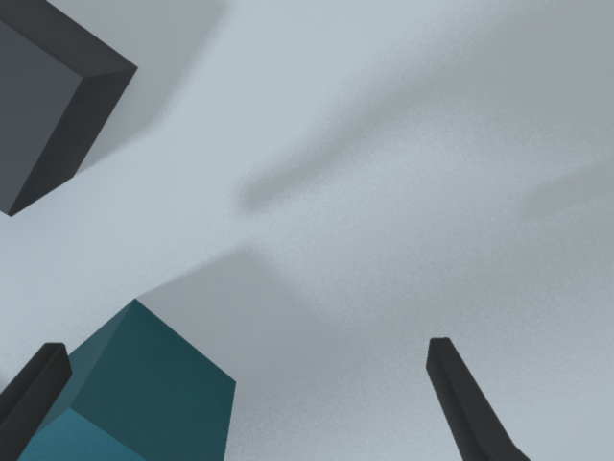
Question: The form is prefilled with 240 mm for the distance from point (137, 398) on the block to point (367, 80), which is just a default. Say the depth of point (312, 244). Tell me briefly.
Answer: Its depth is about 152 mm.

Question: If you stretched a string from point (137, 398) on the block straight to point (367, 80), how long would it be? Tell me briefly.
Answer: ~114 mm

